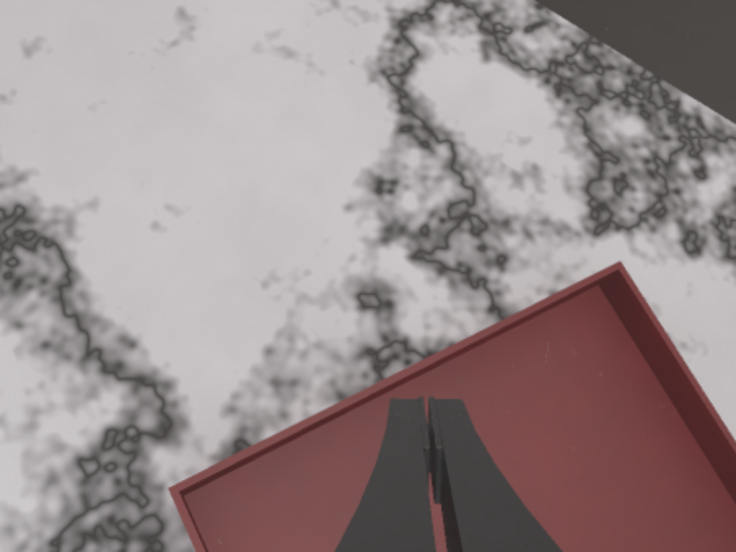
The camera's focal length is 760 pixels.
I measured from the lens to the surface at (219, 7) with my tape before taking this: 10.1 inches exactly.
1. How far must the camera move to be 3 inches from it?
7.1 inches
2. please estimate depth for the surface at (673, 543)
roughly 8.4 inches
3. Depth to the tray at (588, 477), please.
roughly 8.5 inches
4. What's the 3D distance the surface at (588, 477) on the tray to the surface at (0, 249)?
roughly 7.1 inches
